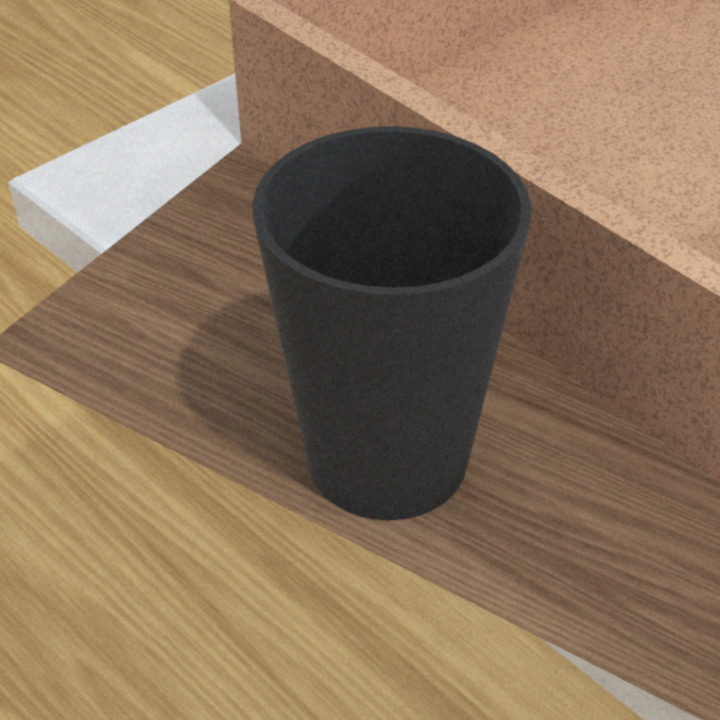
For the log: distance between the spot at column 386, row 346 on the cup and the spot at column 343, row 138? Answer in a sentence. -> Going straight from the spot at column 386, row 346 on the cup to the spot at column 343, row 138 covers 7.8 cm.
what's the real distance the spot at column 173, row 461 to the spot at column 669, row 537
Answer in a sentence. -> Between the spot at column 173, row 461 and the spot at column 669, row 537, the distance is 95.7 cm.
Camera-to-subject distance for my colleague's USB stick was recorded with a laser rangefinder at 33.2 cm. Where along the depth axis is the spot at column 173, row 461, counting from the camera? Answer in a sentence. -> The depth of the spot at column 173, row 461 is 131.4 cm.
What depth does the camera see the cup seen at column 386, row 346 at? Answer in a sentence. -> The cup seen at column 386, row 346 sits 34.5 cm from the camera.
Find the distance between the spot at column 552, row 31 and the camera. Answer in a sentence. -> The camera sees the spot at column 552, row 31 at a depth of 65.4 cm.
